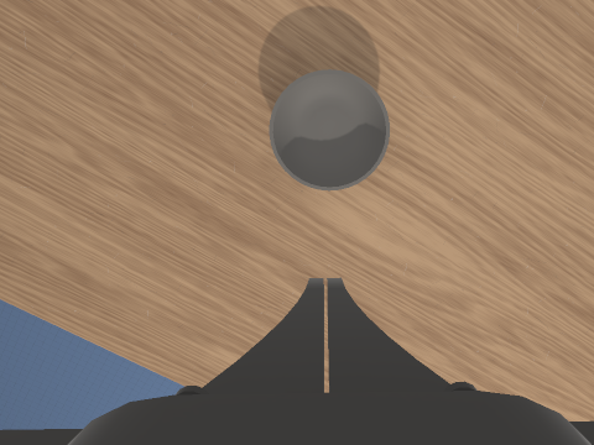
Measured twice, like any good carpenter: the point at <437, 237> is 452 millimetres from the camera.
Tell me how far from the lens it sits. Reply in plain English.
That's 452 millimetres.
